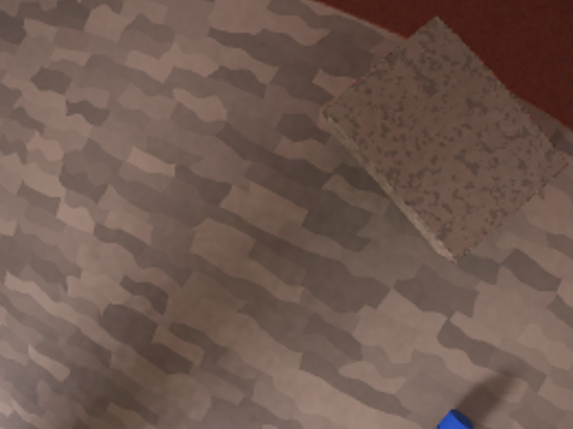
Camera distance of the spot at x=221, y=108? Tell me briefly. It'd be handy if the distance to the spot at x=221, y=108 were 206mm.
It's roughly 245mm from the lens.
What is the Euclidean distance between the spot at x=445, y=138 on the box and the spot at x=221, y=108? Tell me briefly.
That's roughly 121mm.
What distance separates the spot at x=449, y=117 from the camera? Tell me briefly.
Its depth is about 169mm.
